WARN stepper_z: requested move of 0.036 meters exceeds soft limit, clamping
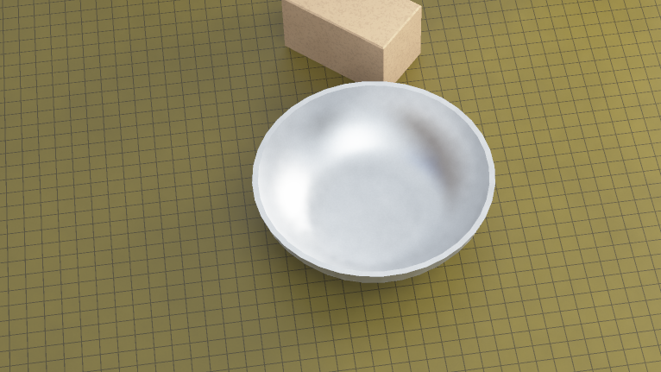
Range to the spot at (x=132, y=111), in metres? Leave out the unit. 0.948
